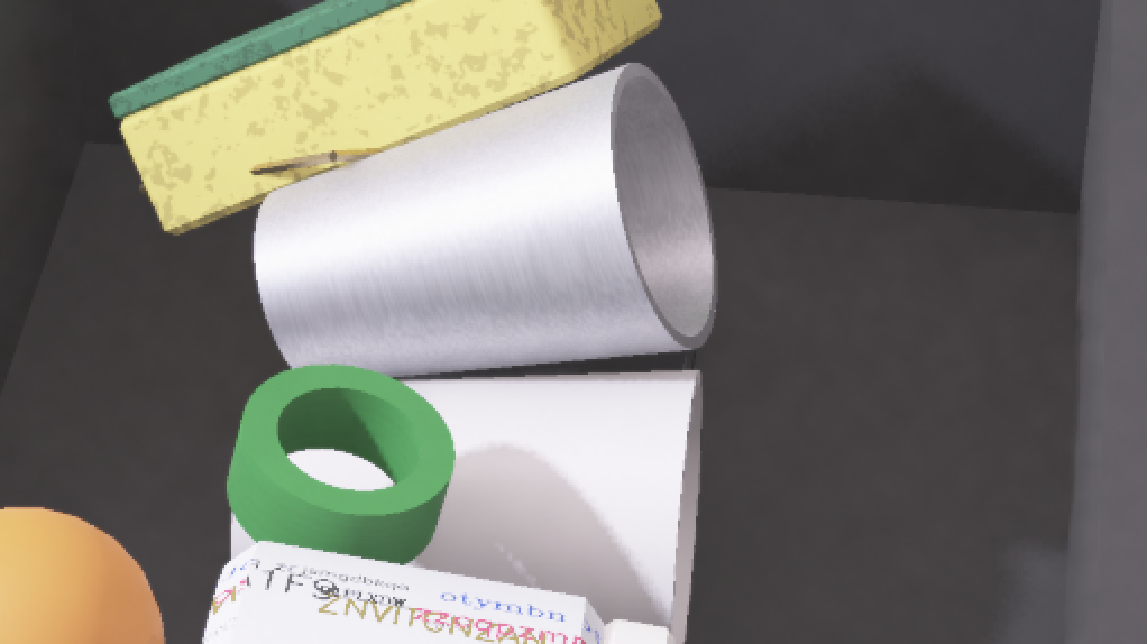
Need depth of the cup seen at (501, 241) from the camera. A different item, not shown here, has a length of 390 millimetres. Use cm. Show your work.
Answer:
Actual span ≈ 10.8 cm
Edges: (254, 244), (707, 202)
Apparent span = √((707 − 254)² + (244 − 202)²) = 455 px
Focal length ≈ 3980 px
Depth = focal length × actual span / apparent span = 3980 × 10.8 / 455 = 94.5 cm
